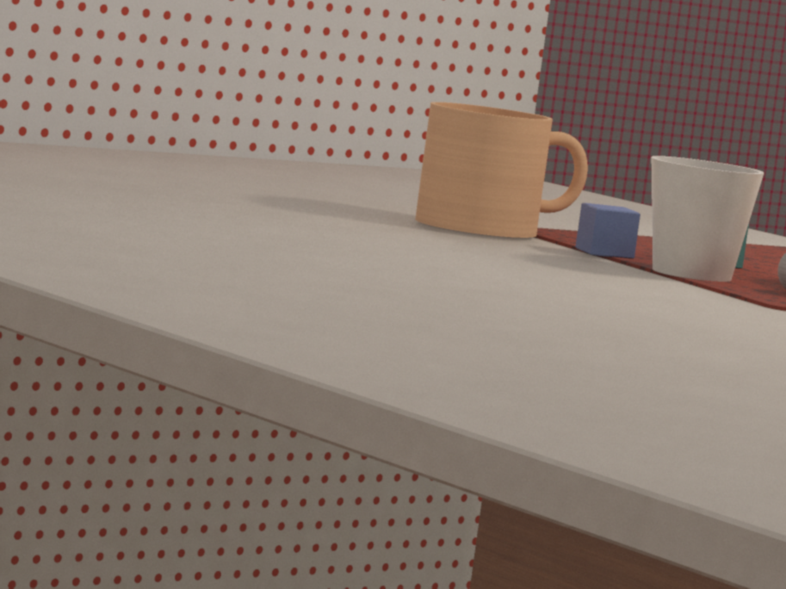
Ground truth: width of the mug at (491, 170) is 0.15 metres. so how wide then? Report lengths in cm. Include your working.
True size ~ 15.0 cm (given)
Answer: 15.0 cm
